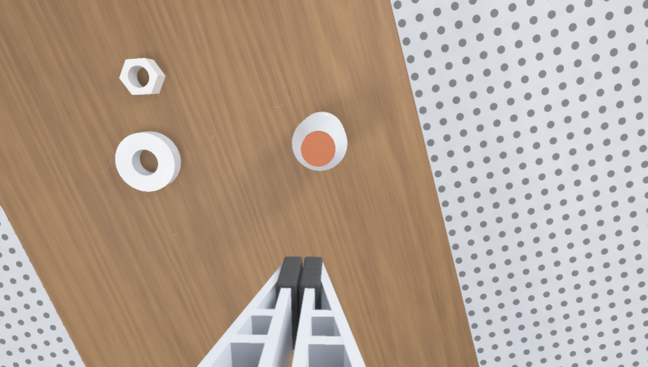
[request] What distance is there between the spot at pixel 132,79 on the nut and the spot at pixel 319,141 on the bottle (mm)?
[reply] 259 millimeters
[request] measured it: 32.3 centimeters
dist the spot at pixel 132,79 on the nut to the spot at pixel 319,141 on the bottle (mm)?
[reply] 323 millimeters
